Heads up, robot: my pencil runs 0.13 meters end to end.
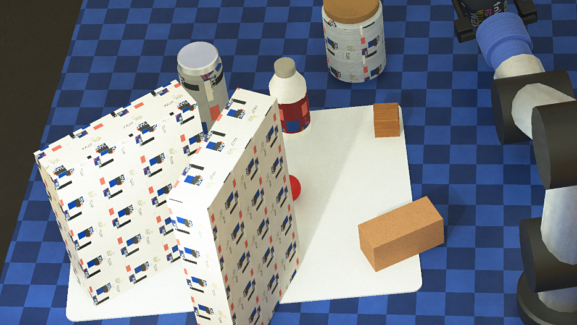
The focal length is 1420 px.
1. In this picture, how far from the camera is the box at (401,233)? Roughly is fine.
Approx. 1.9 meters
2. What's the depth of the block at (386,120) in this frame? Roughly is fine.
Approx. 2 meters
